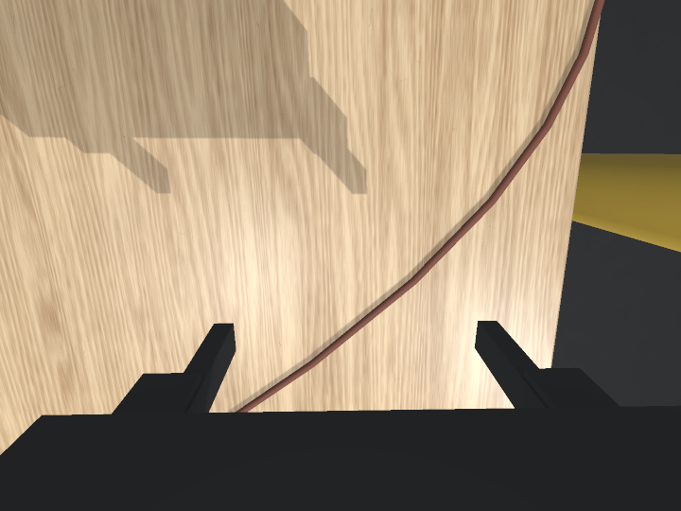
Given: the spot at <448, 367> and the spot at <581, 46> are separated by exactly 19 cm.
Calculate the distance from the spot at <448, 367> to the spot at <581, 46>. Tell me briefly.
It's 19 cm, as stated.
